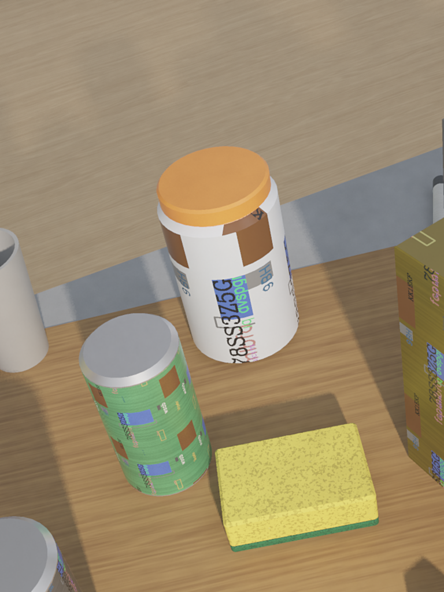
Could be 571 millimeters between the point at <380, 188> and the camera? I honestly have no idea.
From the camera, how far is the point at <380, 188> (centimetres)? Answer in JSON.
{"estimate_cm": 85.4}
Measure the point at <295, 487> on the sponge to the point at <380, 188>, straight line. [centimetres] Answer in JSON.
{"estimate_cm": 37.2}
